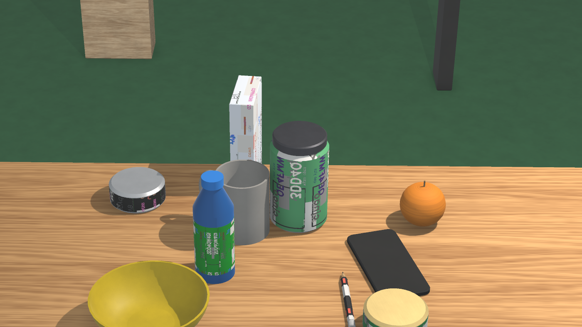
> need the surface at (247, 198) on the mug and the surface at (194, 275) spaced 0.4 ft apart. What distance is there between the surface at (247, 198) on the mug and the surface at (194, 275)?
Approximately 0.5 ft
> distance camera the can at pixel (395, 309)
Approximately 4.9 ft
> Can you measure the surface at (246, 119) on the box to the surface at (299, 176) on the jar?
Approximately 0.4 ft
